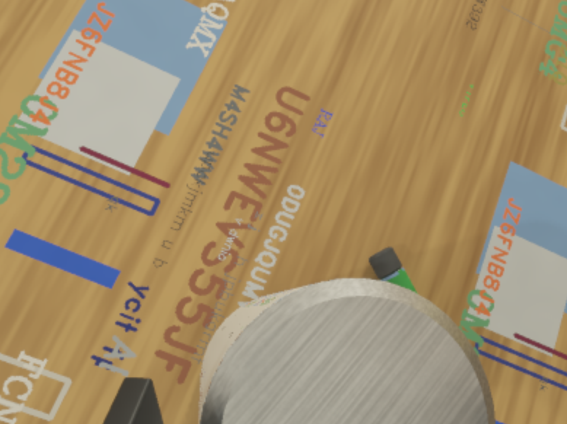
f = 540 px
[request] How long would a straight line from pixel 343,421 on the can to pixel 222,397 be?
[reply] It's about 25 mm.
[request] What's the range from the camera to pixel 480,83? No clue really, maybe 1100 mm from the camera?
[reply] Around 269 mm.
